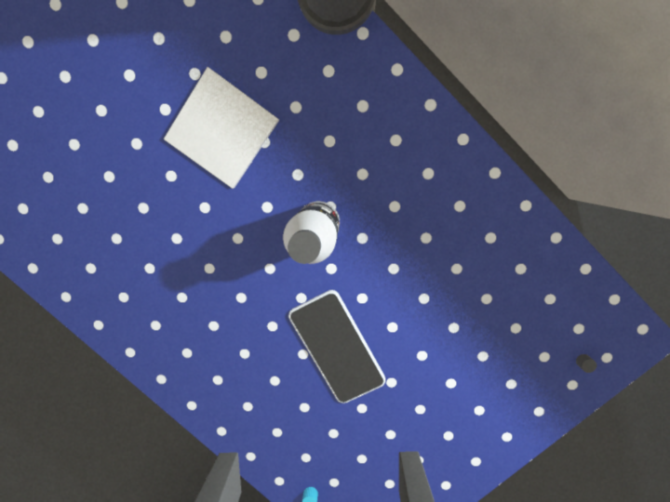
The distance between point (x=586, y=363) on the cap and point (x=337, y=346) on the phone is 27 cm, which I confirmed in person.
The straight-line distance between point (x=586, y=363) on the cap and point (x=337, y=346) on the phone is 27 cm.
